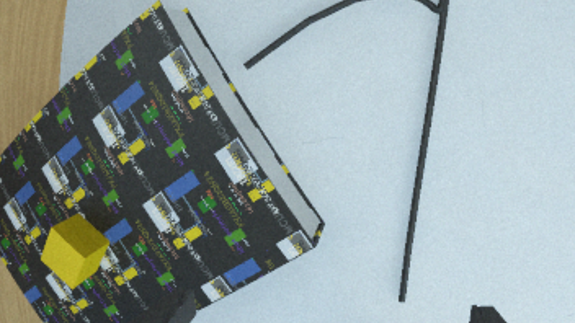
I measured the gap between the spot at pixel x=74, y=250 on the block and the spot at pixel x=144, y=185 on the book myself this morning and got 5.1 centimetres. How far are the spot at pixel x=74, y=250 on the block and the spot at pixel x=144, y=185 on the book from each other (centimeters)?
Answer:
The answer is 5.1 centimetres.
